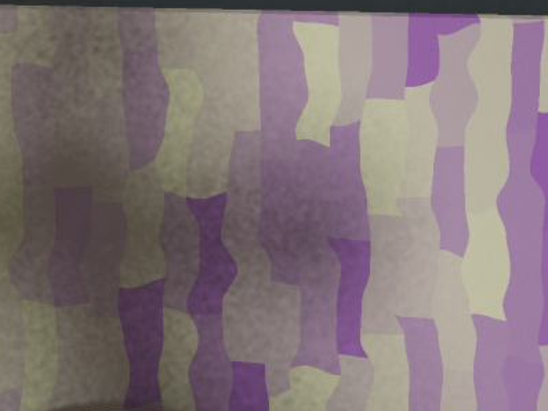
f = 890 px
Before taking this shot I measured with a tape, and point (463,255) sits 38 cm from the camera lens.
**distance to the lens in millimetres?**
380 mm.

